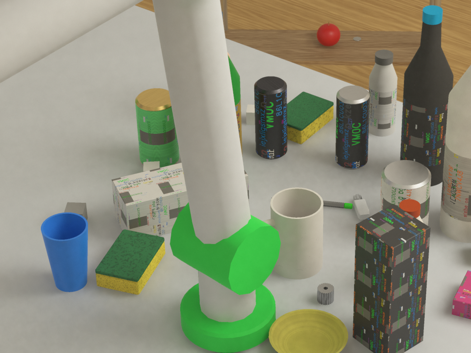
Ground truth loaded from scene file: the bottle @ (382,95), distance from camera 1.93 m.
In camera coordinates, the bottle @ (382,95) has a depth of 1.93 m.
